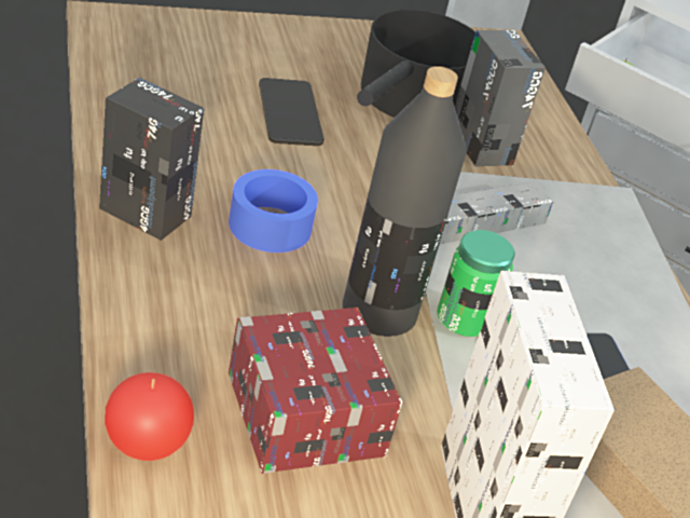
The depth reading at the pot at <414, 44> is 174 cm.
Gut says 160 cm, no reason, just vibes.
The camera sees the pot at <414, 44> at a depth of 174 cm.
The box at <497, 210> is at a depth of 144 cm.
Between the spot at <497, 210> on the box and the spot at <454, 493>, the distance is 45 cm.
